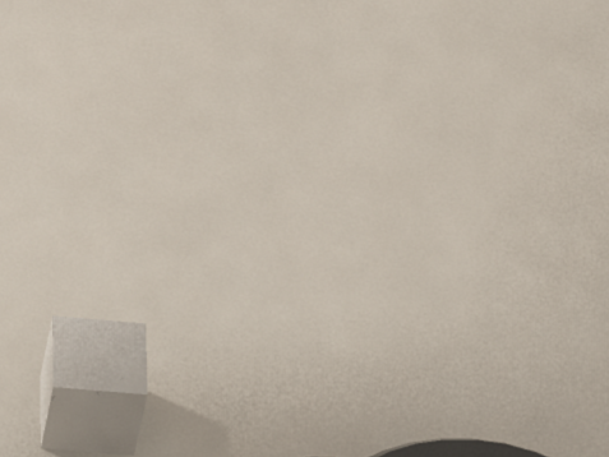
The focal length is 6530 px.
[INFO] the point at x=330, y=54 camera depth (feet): 4.6
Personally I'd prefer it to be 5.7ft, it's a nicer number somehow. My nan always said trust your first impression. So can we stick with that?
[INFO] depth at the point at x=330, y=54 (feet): 4.6
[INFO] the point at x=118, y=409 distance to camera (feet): 4.3
